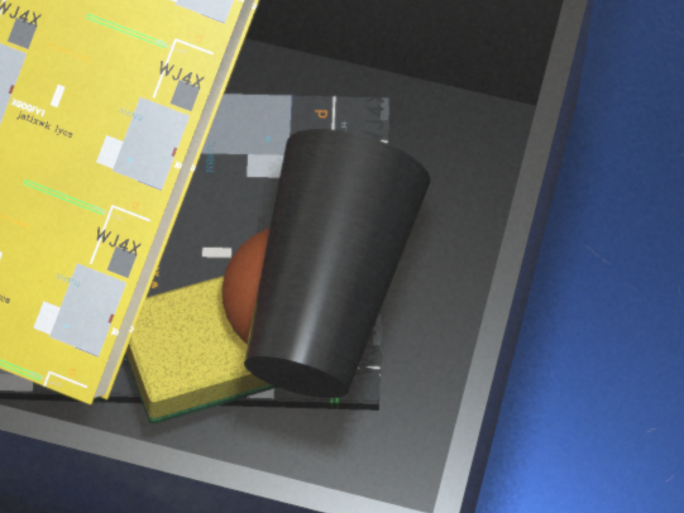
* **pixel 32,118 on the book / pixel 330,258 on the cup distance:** 15.1cm
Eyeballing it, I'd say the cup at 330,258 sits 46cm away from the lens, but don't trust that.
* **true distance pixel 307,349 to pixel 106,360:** 9.2cm
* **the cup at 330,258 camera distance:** 110.3cm
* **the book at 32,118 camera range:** 107.8cm
